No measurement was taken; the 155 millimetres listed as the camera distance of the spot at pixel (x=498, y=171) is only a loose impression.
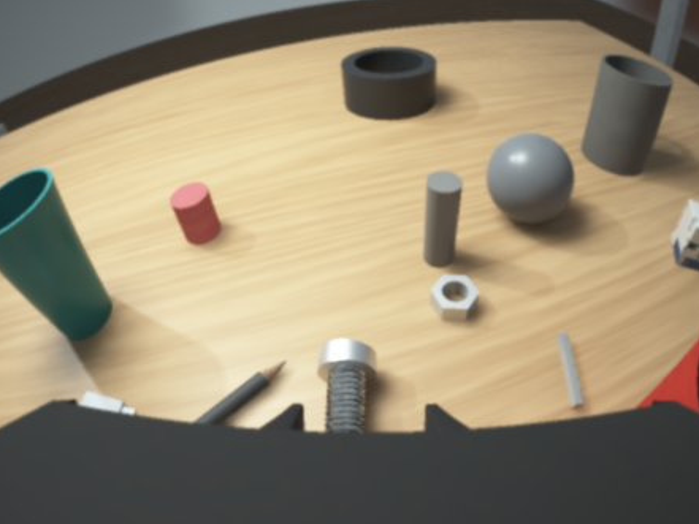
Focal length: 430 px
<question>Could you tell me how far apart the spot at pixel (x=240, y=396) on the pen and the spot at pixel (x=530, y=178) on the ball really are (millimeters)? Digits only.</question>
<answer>223</answer>
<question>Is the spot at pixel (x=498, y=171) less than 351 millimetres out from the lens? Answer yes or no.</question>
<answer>yes</answer>
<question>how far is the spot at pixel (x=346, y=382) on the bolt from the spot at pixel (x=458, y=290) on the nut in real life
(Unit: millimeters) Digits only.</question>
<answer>99</answer>
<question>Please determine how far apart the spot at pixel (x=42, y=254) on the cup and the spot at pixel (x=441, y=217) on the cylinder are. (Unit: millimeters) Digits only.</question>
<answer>240</answer>
